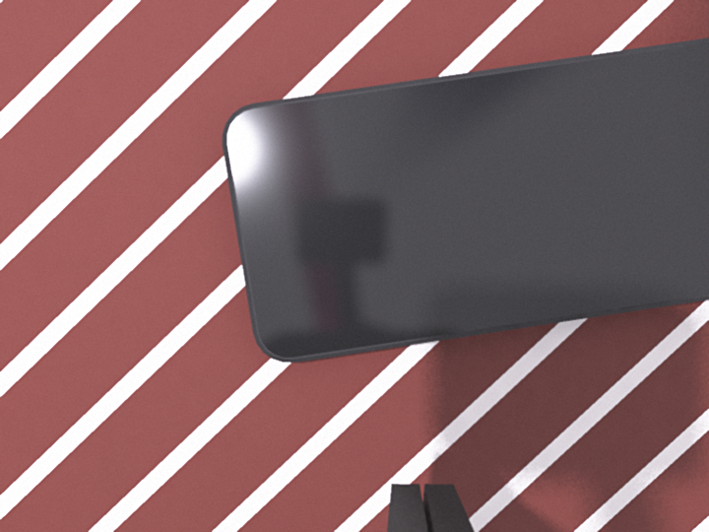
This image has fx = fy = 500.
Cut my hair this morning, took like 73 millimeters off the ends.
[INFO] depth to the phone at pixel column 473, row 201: 141 millimeters.
